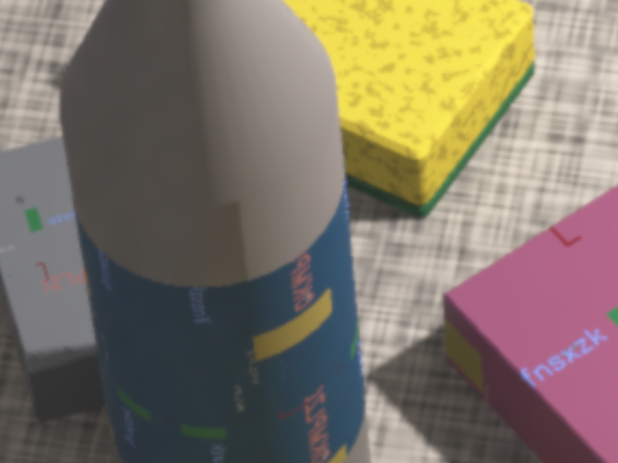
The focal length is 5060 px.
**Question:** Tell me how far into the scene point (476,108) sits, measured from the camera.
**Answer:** 1.6m

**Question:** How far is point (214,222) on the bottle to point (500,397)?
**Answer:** 0.2m

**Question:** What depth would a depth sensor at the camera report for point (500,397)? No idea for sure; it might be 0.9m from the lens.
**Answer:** 1.5m

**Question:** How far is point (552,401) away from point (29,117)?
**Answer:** 0.2m

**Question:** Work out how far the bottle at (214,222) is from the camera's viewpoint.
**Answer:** 1.4m

